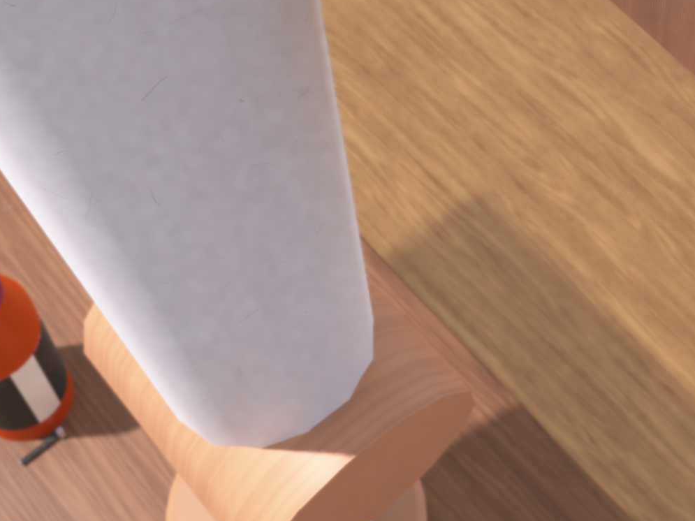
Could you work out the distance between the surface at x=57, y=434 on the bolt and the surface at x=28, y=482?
Just about 0.9 in.
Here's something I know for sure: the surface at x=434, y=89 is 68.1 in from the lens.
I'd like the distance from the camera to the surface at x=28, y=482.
22 in.
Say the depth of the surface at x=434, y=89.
Depth: 68.1 in.
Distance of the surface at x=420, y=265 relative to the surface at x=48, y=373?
It comes to 43.2 in.
